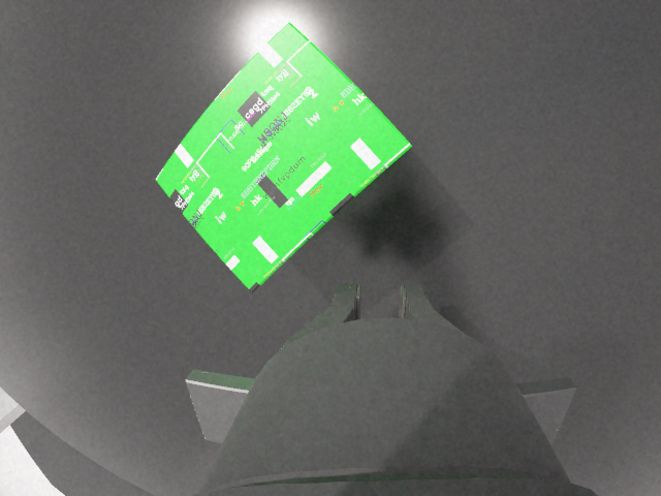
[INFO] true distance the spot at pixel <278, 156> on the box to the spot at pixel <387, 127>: 4 centimetres
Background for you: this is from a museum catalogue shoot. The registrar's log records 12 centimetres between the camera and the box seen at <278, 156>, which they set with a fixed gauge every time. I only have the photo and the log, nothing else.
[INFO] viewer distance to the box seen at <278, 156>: 12 centimetres
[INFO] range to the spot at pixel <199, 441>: 29 centimetres
